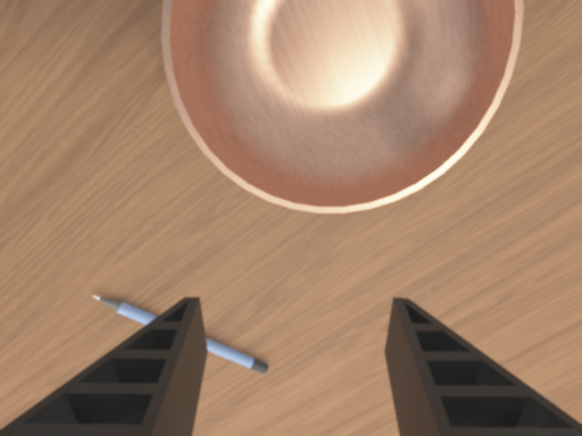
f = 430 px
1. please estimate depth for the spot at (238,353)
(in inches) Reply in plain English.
It's 11.4 inches away.
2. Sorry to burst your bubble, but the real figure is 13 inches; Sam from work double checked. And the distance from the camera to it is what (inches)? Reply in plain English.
Using the given value, 13 inches.
